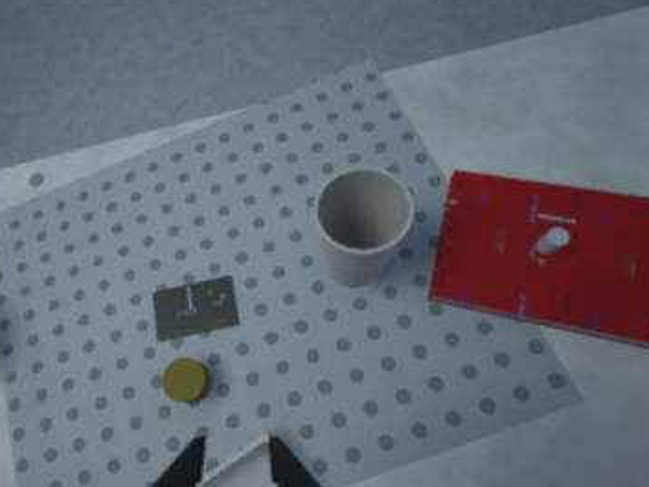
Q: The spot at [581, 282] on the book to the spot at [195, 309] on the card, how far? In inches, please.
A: It's about 13.5 inches.
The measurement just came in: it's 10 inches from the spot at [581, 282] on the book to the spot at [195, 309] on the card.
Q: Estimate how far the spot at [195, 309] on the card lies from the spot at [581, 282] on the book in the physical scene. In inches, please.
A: It's 10 inches, as stated.
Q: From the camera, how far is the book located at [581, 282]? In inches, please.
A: 11.7 inches.
